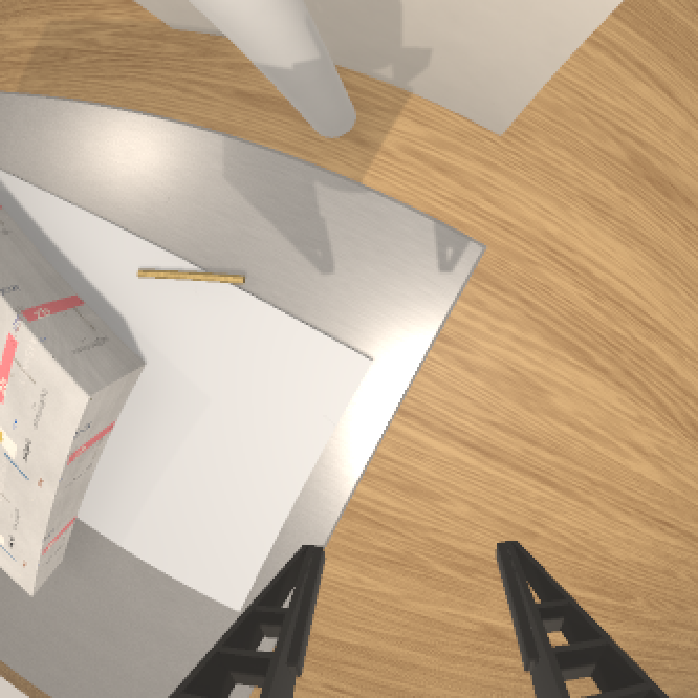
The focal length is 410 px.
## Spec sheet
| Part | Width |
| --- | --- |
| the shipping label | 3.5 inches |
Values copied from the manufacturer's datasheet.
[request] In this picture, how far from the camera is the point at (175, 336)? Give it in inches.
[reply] 8.9
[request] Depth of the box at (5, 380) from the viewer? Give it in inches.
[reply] 7.5
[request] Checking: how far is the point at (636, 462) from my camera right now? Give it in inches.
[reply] 33.3
